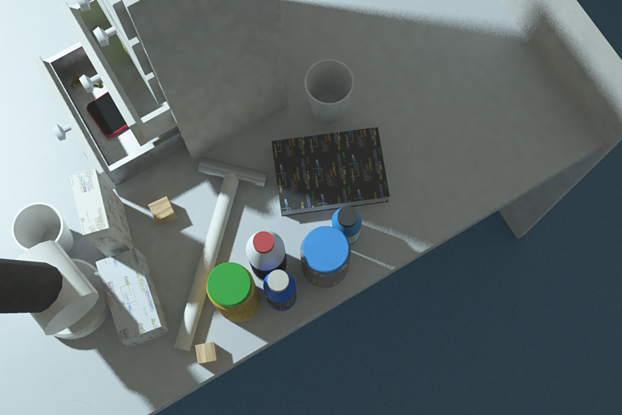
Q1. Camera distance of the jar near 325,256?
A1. Around 4 ft

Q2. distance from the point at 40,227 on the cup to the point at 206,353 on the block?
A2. Around 1.1 ft

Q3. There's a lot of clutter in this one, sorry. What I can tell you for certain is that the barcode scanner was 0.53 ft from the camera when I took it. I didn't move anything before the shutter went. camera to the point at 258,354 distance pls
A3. Around 6.4 ft

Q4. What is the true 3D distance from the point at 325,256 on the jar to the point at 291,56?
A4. Around 1.3 ft

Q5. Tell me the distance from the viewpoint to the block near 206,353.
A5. Around 4.2 ft

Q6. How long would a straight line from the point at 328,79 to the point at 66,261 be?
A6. Around 1.6 ft

